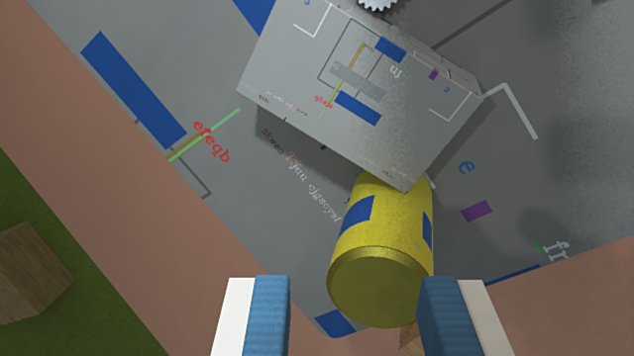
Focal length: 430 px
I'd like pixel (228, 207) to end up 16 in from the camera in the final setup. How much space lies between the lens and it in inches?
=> About 16.2 in.
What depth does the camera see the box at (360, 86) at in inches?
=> About 10.7 in.
